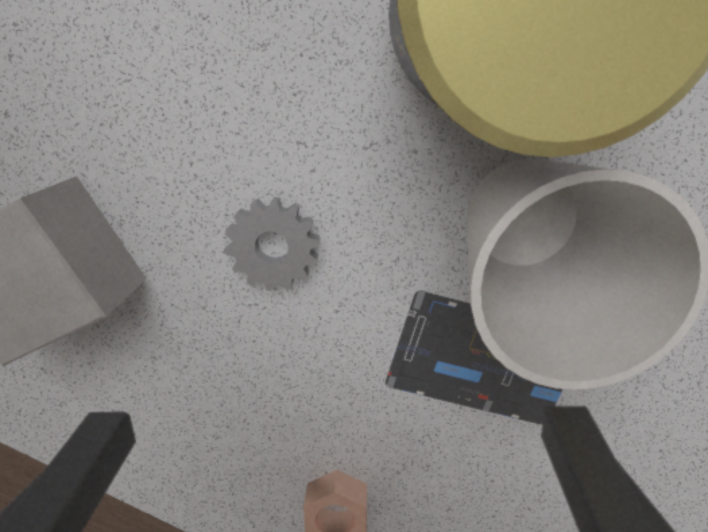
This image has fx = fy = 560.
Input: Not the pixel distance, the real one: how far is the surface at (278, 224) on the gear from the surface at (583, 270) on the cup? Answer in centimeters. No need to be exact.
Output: 13cm
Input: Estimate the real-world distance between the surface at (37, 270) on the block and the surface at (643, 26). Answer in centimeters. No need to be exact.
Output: 21cm
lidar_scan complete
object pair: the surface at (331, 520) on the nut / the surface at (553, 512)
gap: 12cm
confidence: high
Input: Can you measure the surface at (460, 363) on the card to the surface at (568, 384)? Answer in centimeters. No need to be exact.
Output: 9cm
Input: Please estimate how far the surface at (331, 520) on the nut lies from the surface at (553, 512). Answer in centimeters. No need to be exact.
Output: 12cm
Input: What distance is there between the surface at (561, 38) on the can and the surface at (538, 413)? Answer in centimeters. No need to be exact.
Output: 20cm
